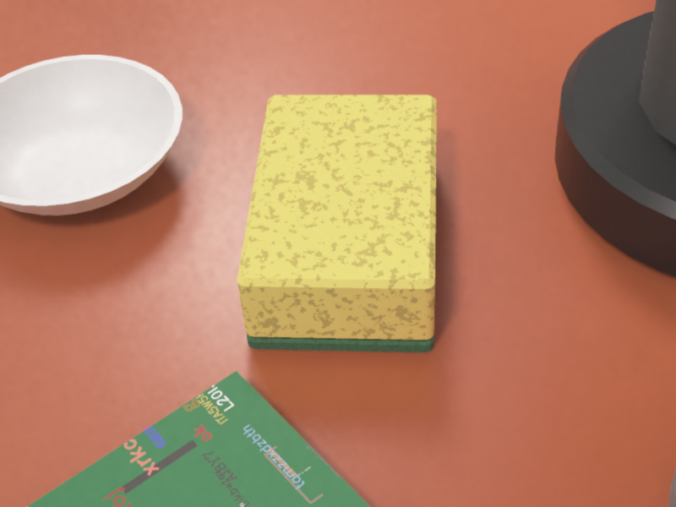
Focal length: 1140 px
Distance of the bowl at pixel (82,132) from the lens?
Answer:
about 19.2in
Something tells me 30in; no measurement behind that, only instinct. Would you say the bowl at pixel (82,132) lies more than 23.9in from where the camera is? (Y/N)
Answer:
N
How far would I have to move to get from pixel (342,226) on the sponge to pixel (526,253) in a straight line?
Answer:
about 3.1in
